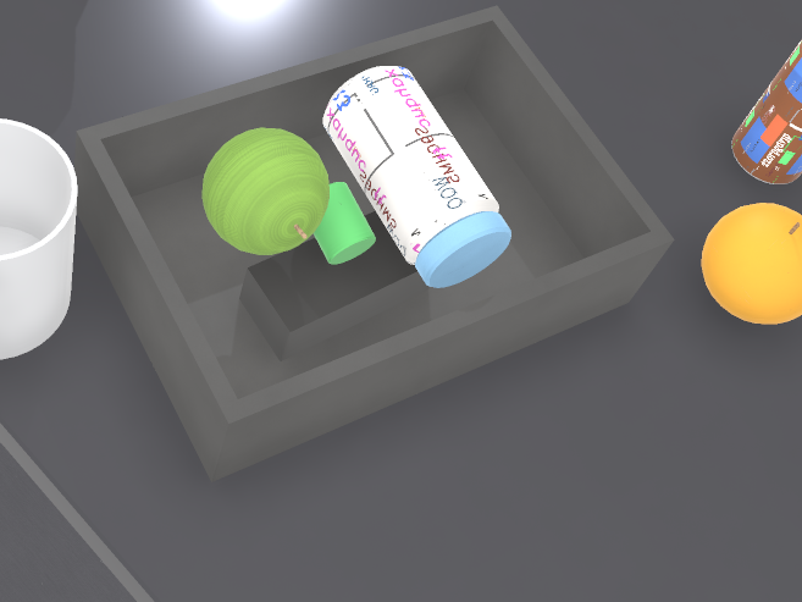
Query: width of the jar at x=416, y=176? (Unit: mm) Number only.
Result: 61
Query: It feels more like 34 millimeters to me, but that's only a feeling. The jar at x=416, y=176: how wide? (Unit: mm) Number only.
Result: 61
